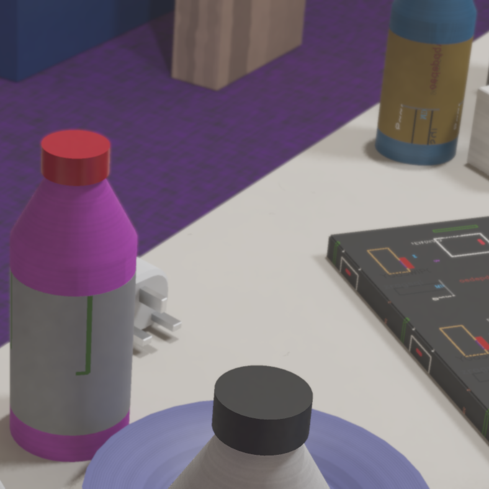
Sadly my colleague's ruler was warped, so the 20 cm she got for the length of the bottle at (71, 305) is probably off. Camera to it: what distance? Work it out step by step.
Real size ≈ 15.4 cm
Edges: (69, 462), (75, 130)
Size in pixels = √((75 - 69)² + (462 - 130)²) = 332 px
Focal length ≈ 1560 px
Depth = focal length × real size / size in pixels = 1560 × 15.4 / 332 = 72.4 cm
